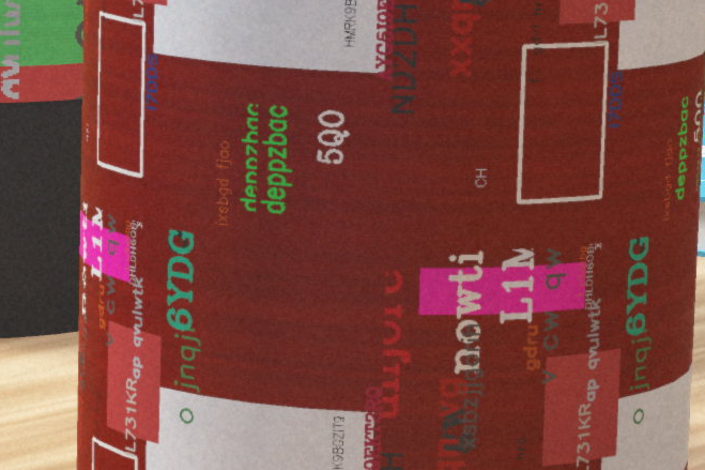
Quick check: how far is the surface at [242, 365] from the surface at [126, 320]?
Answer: 1.9 cm.
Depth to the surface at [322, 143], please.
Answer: 44.4 cm.
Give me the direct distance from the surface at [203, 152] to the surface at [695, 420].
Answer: 15.6 cm.
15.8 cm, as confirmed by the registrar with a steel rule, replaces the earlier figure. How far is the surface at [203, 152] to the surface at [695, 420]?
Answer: 15.8 cm.
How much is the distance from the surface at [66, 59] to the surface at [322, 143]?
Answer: 19.5 cm.
